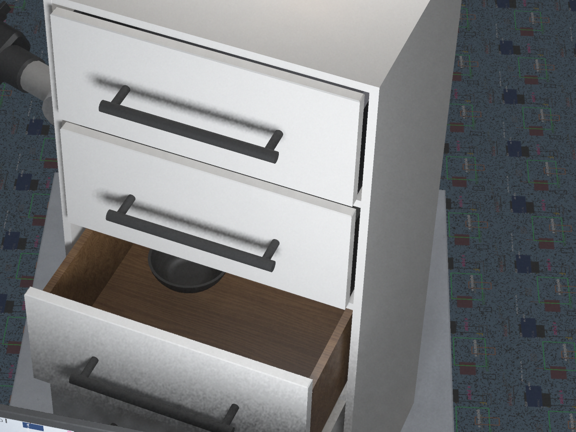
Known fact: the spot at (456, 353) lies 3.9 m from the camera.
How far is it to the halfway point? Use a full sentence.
It works out to 1.95 m.

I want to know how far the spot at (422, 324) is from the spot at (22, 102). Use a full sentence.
As the crow flies, the spot at (422, 324) to the spot at (22, 102) is 2.3 m.

